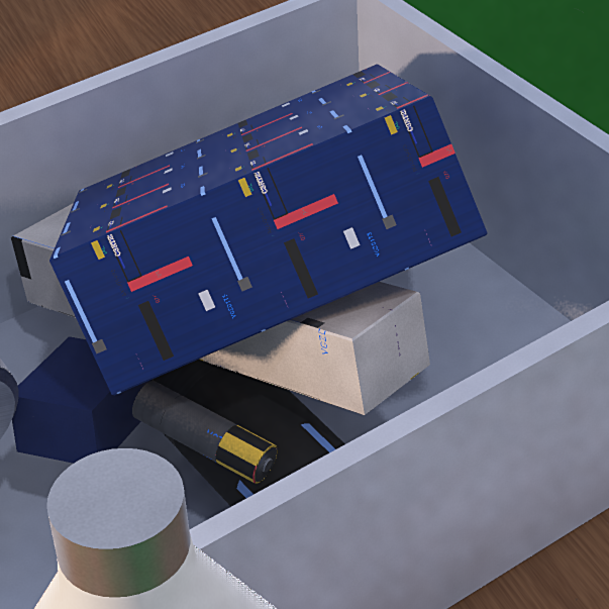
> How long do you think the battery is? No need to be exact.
about 0.07 m
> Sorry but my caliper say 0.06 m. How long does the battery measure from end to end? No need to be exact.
0.06 m
